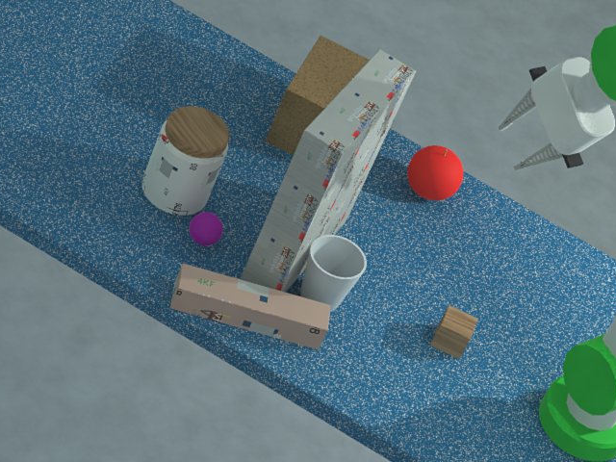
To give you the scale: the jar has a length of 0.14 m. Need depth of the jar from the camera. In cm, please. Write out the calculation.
Actual size: about 14.0 cm (as stated)
Opposite edges: (165, 211), (206, 109)
Apparent size = sqrt((206 - 165)^2 + (211 - 109)^2) = 110 px
Focal length: about 2350 px
Distance from the camera = focal length * actual size / apparent size = 2350 * 14.0 / 110 = 299.1 cm
